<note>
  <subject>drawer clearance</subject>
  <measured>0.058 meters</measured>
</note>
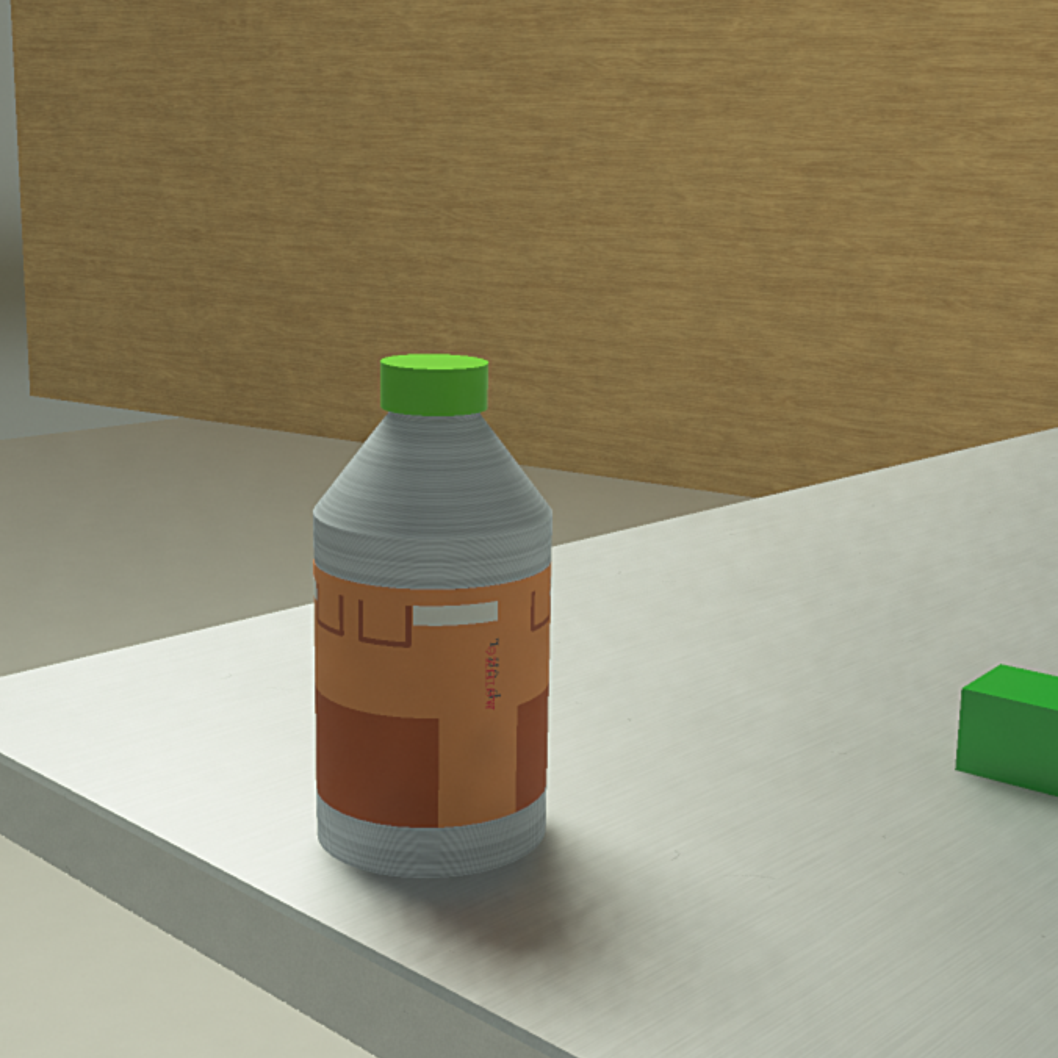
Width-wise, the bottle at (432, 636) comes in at 0.065 meters.
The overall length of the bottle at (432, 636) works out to 0.145 meters.
